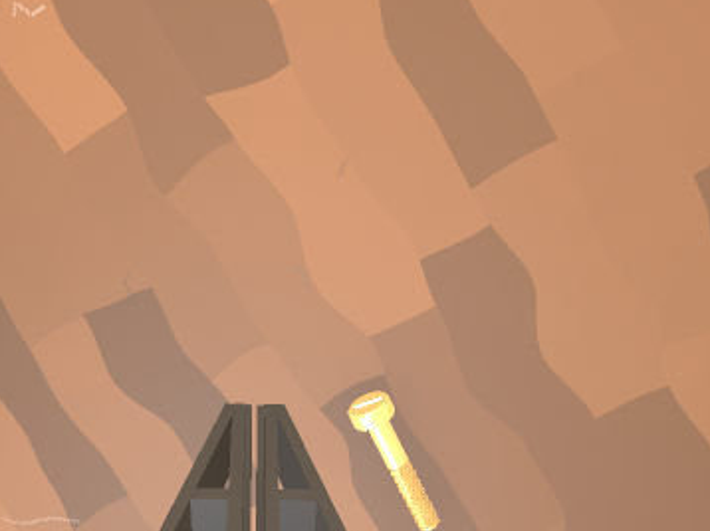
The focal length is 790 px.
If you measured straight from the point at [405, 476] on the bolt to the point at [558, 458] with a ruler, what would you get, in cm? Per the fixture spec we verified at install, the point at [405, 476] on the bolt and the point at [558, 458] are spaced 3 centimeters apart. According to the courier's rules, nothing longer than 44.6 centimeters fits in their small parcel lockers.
3 centimeters
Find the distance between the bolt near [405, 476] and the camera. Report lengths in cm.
15.7 centimeters
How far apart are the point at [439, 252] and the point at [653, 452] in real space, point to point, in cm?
5.7 centimeters
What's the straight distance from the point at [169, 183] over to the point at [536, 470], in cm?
9.1 centimeters
